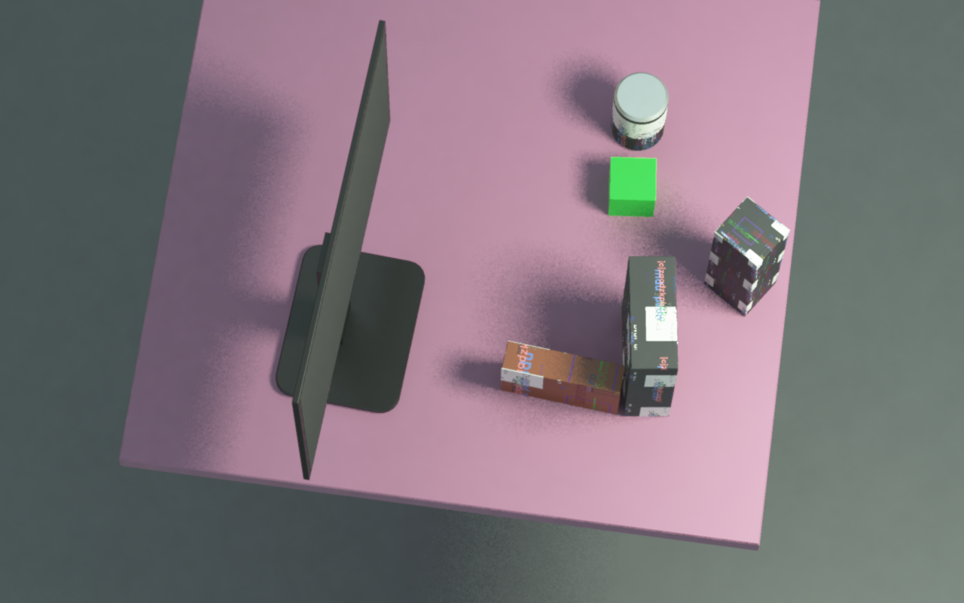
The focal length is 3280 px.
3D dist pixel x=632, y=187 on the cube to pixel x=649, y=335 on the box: 1 foot.
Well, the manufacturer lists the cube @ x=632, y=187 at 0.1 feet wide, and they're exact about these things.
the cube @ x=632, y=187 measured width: 0.1 feet.
